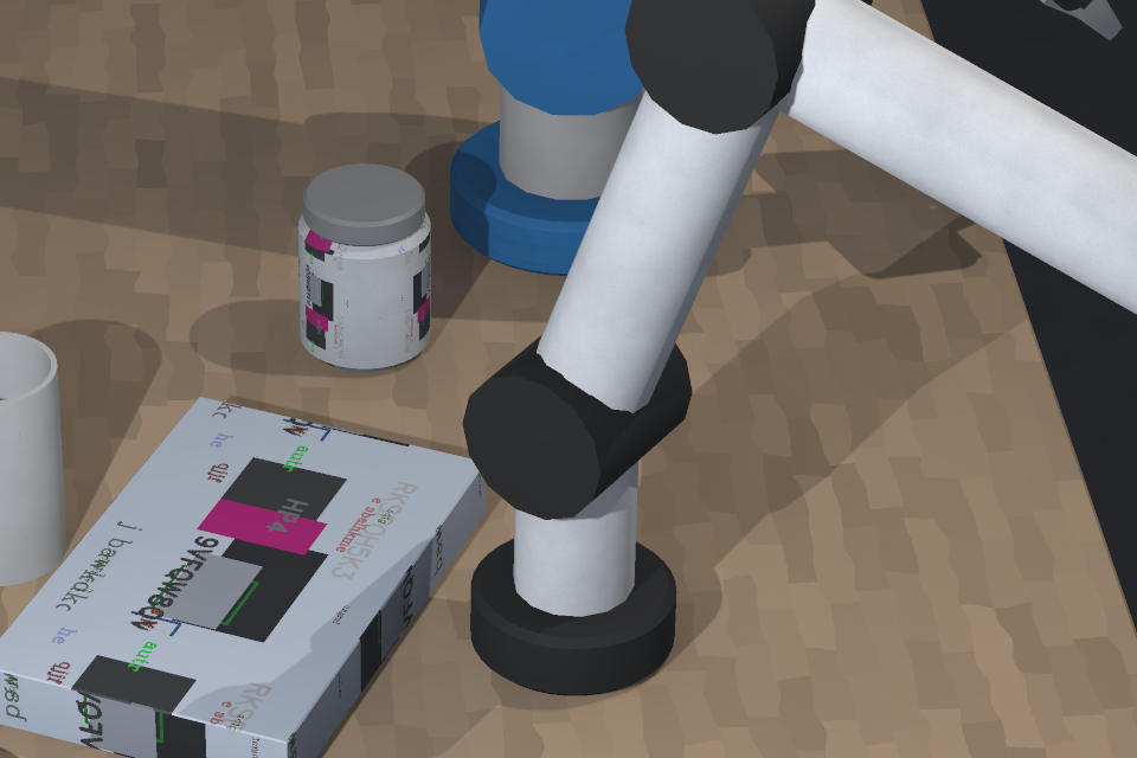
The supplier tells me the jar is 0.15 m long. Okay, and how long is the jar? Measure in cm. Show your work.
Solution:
Physical span ≈ 15.0 cm (given)
No estimate is needed, so the answer is 15.0 cm.
